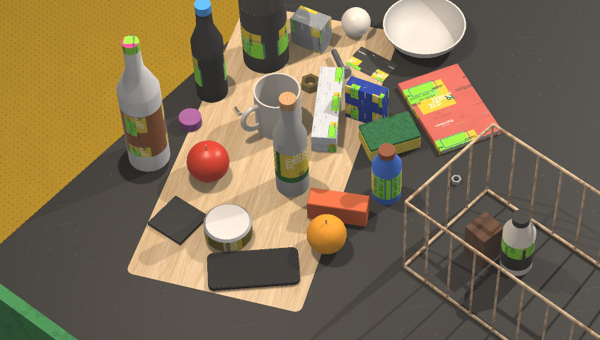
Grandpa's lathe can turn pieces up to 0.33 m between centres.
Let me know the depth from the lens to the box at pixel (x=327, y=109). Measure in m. 2.91 m.
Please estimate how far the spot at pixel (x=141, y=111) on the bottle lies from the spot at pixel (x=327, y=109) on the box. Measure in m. It comes to 0.36 m.
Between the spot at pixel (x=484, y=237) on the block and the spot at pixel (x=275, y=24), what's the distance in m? It's about 0.58 m.
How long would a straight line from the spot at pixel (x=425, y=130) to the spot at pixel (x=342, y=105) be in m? roughly 0.17 m
